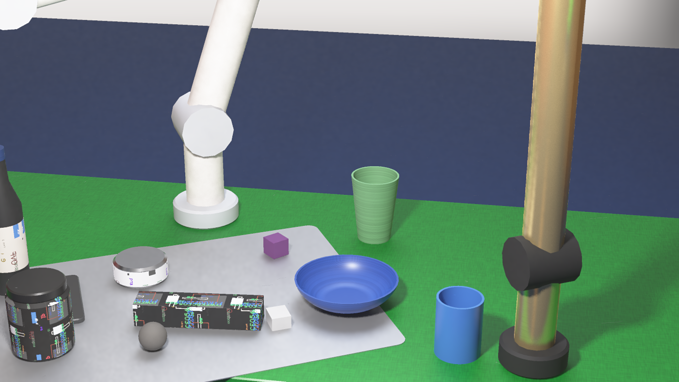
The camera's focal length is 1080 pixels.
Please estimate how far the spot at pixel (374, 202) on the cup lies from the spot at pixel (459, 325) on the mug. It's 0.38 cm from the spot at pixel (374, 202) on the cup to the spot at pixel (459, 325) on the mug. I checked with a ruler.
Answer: That 0.38 cm doesn't fit this picture. I'd estimate 0.38 m.
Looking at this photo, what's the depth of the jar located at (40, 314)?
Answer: 1.45 m
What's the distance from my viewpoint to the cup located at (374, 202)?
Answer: 1.79 m
